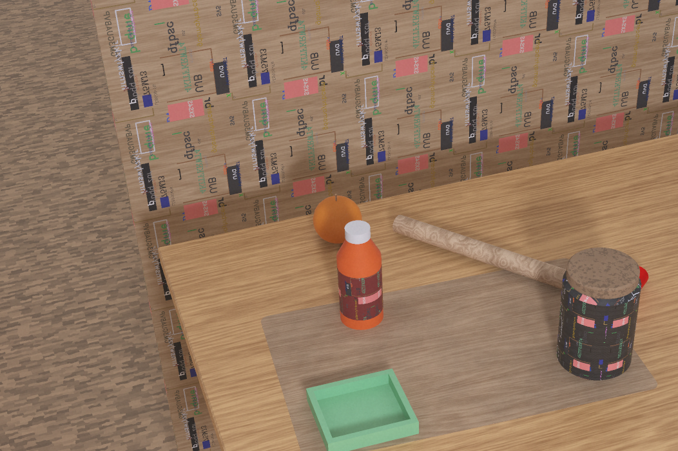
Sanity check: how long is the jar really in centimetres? 15
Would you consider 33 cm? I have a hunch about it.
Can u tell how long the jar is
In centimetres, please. 15
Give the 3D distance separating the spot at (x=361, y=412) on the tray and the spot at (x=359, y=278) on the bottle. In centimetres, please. 17
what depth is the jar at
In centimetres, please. 125
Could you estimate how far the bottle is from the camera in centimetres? 136
